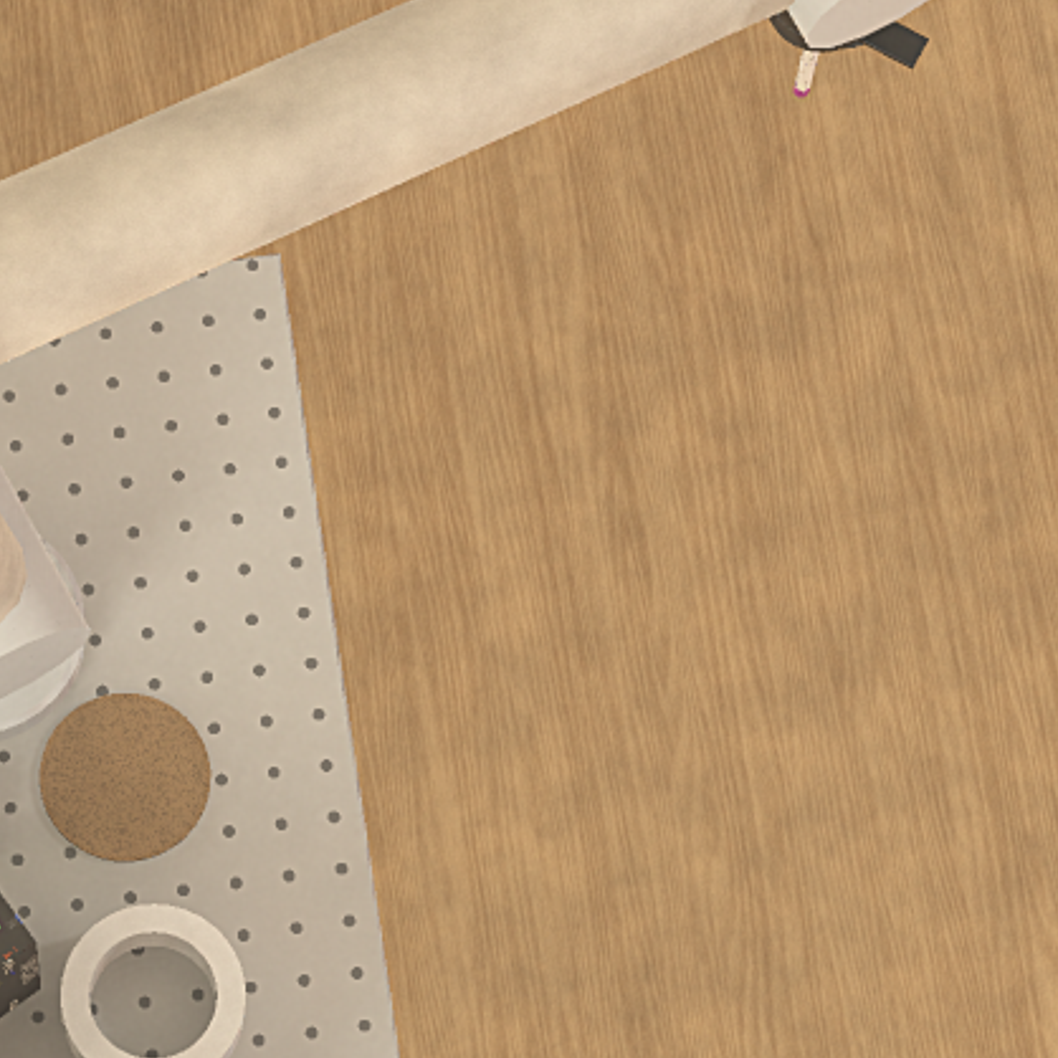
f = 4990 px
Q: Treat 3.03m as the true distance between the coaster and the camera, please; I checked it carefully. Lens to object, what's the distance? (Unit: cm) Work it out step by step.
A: Depth = 303.0 cm (your figure)
No estimate is needed, so the answer is 303.0 cm.
